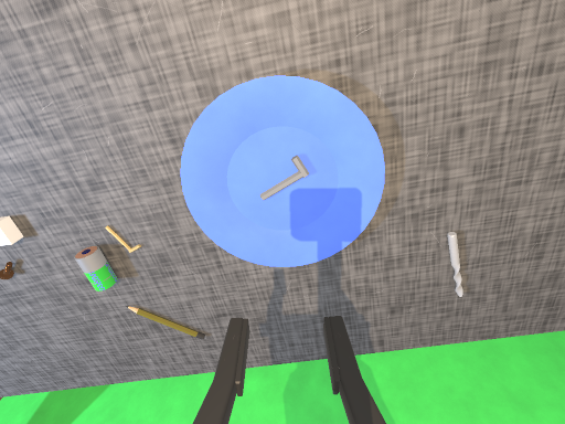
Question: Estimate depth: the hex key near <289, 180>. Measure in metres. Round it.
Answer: About 0.28 m

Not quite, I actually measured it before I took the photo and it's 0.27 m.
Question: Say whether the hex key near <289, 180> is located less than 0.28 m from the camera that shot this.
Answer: Yep

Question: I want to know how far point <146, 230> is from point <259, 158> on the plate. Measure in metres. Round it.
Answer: About 0.16 m

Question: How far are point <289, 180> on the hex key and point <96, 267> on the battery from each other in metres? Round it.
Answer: About 0.24 m

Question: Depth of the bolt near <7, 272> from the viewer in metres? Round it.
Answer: About 0.33 m

